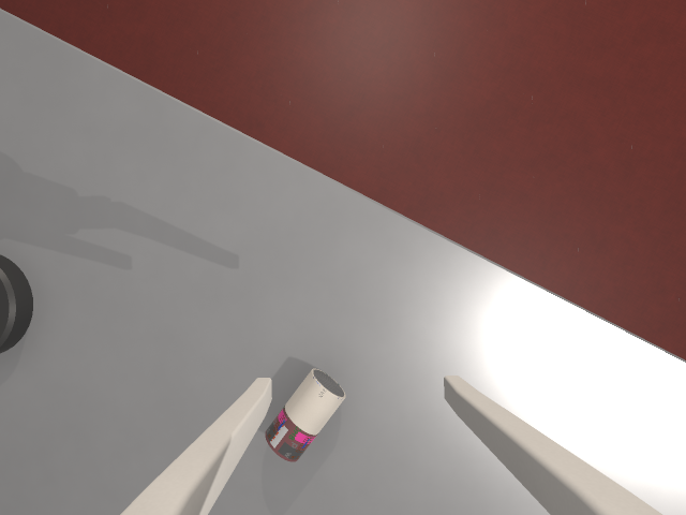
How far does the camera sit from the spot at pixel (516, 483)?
Roughly 30.7 cm.
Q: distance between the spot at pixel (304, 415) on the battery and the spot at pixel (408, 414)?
Around 8.8 cm, point to point.
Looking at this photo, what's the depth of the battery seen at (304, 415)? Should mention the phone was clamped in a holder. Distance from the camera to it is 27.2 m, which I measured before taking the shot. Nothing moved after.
It looks closer to 27.2 cm, so I'd double-check that 27.2 m.
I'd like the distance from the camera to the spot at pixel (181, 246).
About 30.2 cm from the camera.
